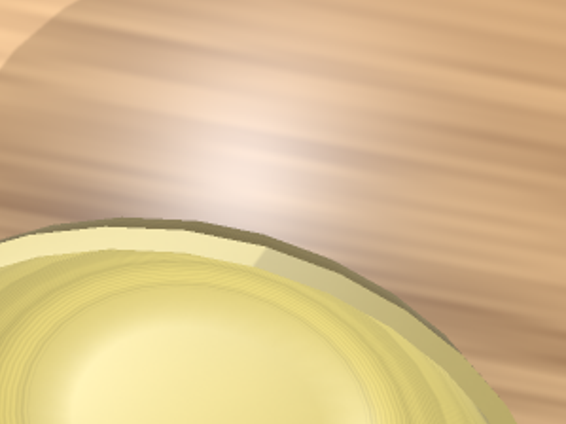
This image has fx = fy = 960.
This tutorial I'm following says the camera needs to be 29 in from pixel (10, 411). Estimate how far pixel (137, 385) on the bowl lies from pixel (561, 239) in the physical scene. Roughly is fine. 3 in
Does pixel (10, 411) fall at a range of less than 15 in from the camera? yes
